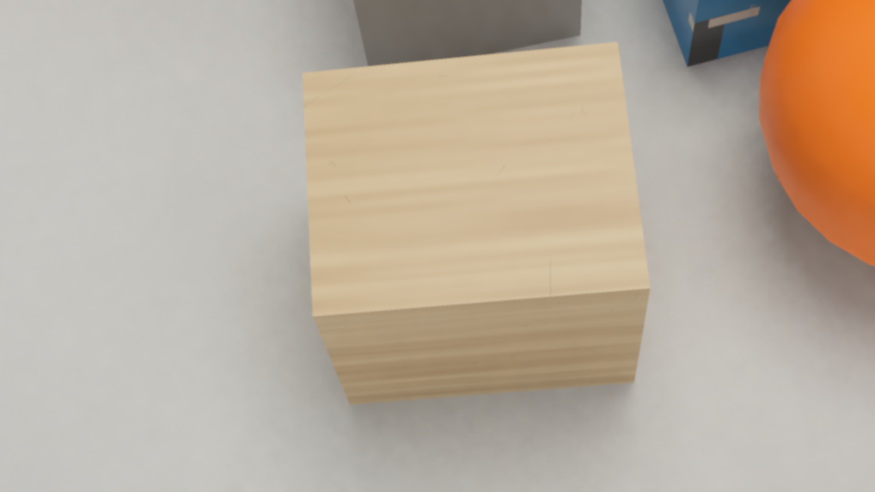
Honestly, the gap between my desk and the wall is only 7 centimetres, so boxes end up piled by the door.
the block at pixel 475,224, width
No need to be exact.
The block at pixel 475,224 has a width of 6 centimetres.
